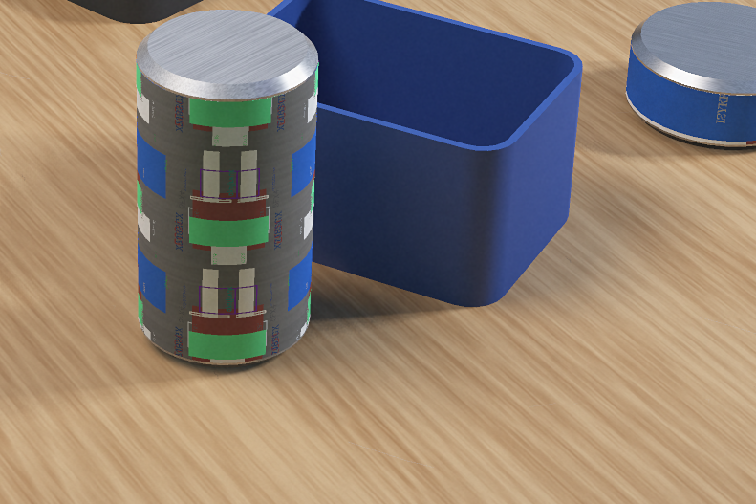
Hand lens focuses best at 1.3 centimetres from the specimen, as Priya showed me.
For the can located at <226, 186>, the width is 6.5 centimetres.
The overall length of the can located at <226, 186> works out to 13.3 centimetres.
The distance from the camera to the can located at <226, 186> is 88.8 centimetres.
